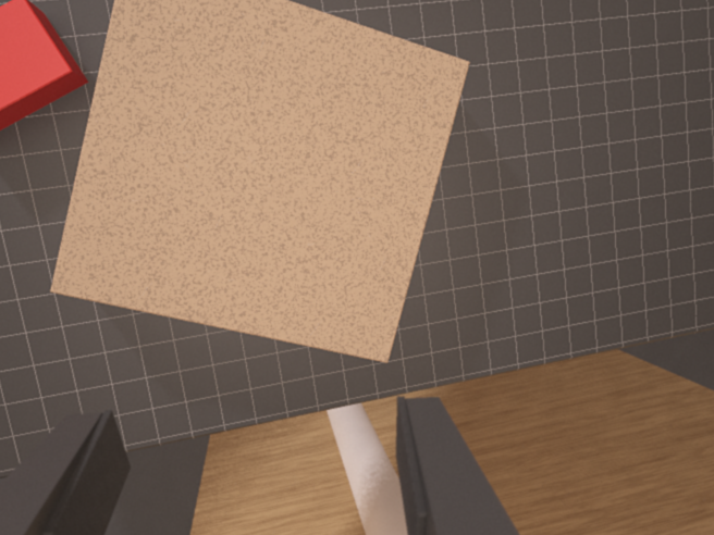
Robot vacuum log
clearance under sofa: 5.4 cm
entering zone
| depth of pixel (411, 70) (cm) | 27.3 |
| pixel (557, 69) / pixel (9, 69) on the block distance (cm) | 31.2 |
